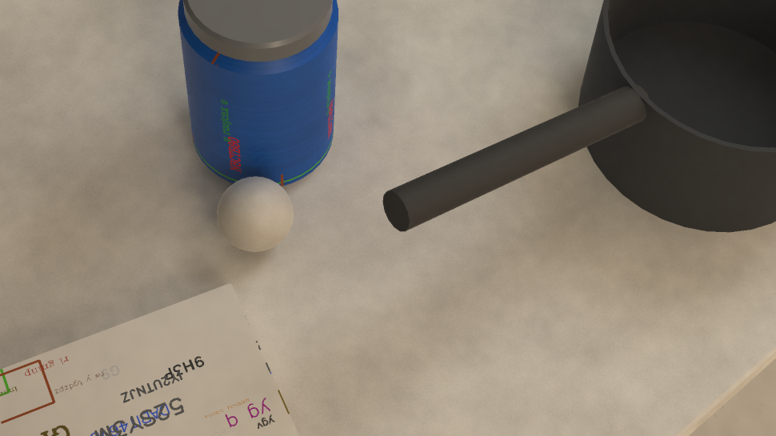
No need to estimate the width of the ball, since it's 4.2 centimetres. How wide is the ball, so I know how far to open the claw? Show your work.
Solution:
Actual span ≈ 4.2 cm (given)
There's nothing to calculate: the width is 4.2 cm.
